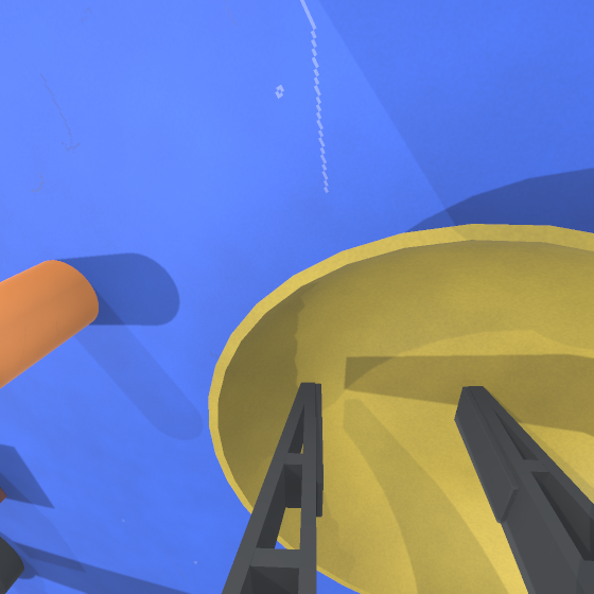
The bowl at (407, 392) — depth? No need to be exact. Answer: I'd estimate 12cm.
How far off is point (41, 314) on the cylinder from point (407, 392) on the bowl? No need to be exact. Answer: That's roughly 12cm.
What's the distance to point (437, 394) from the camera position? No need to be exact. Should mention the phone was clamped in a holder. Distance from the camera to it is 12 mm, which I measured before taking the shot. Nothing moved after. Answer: Roughly 12cm. The 12 mm figure must have the wrong number or unit.
